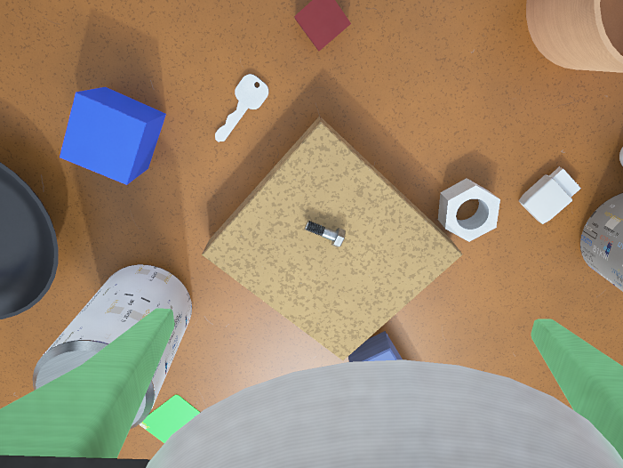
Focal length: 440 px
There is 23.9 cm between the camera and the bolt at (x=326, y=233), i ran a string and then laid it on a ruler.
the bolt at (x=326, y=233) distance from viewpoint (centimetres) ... 23.9
